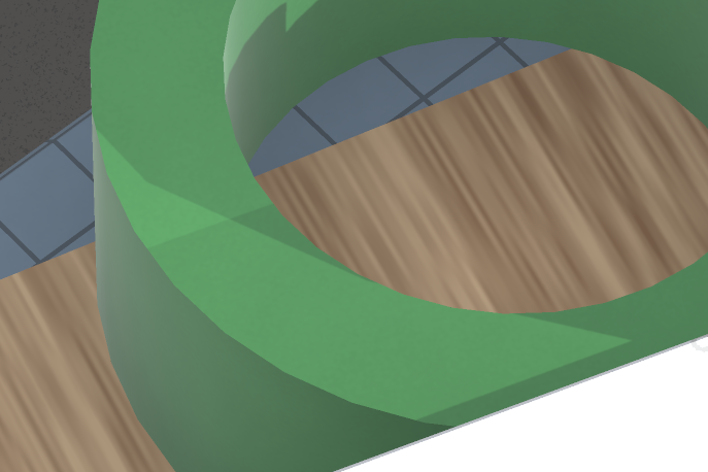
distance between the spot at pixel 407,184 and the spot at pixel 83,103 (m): 1.086
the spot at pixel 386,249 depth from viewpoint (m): 0.82
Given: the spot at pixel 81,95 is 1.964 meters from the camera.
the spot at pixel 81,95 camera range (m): 1.964
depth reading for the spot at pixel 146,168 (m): 0.791
